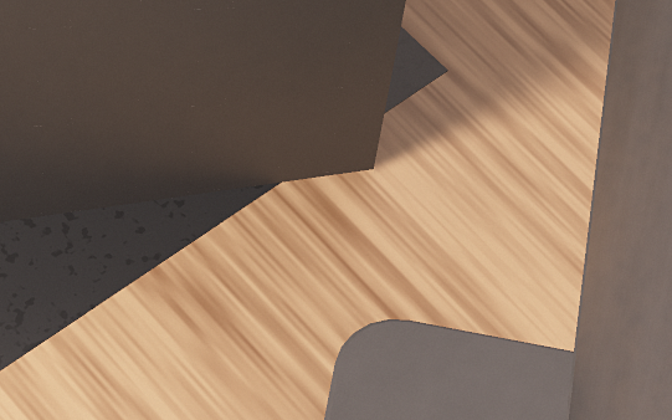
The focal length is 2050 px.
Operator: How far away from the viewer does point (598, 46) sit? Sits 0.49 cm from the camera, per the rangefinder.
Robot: That 0.49 cm doesn't fit this picture. I'd estimate 90.5 cm.
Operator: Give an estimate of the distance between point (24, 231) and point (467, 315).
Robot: Roughly 17.8 cm
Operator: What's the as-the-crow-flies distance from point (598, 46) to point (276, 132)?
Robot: Roughly 16.9 cm
